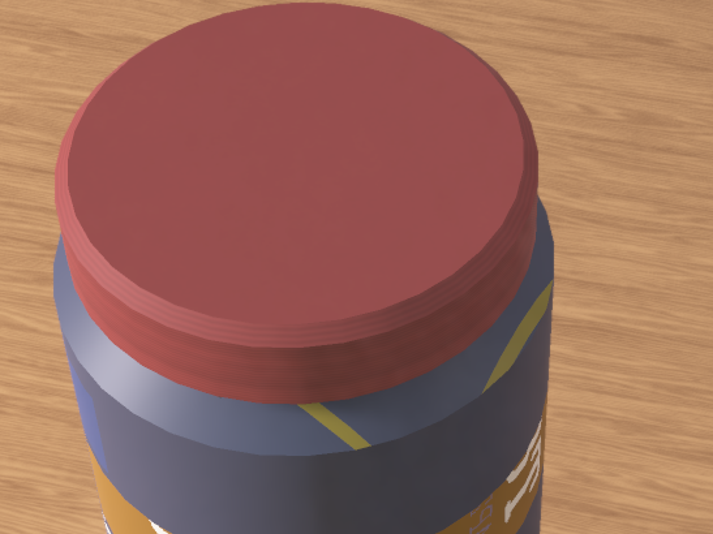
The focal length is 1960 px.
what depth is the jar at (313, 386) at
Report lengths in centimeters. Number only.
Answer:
24.2
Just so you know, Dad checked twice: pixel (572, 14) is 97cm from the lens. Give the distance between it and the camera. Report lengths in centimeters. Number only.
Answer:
97
